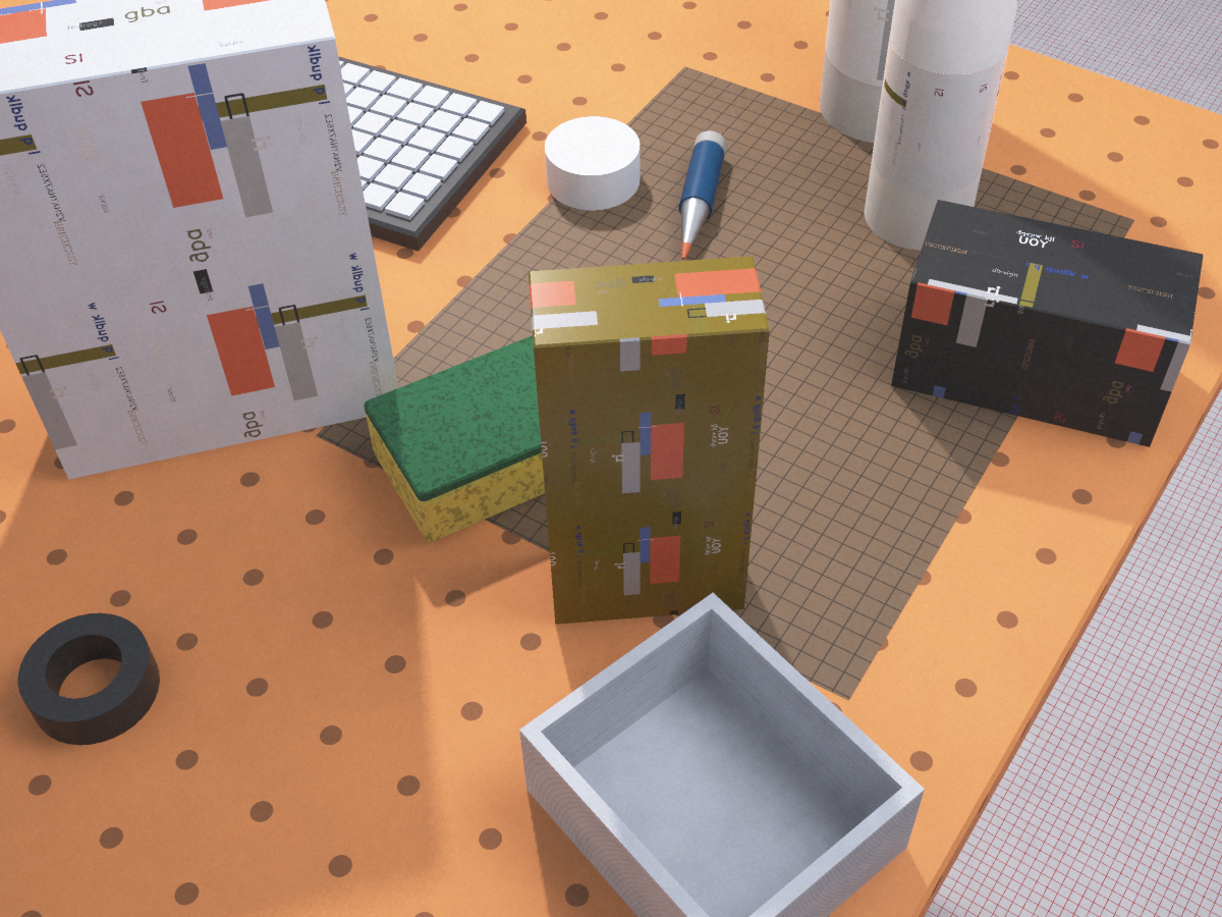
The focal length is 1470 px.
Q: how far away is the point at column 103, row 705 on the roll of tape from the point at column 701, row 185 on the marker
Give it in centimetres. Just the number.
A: 42.7
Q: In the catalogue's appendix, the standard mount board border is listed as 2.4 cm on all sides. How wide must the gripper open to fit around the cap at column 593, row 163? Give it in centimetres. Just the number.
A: 5.3
